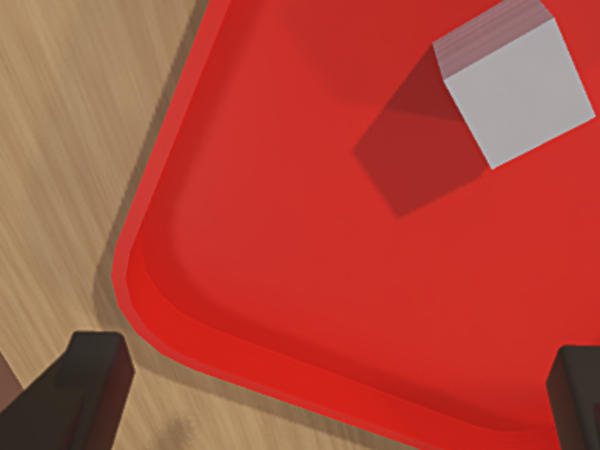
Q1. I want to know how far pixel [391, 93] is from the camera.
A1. Seen from the camera, pixel [391, 93] lies at a depth of 22.3 cm.

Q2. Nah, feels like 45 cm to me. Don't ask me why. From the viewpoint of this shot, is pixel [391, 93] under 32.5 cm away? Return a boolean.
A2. True

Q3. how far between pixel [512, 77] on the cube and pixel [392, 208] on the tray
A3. From pixel [512, 77] on the cube to pixel [392, 208] on the tray it is 7.6 cm.

